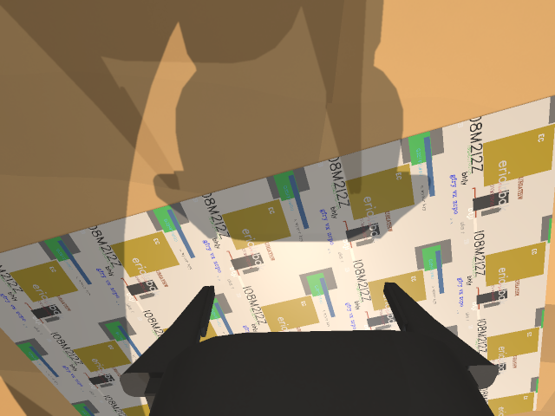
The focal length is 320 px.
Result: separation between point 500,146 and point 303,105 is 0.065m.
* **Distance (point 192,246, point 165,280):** 0.02m
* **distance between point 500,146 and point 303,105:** 0.065m
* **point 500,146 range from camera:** 0.101m
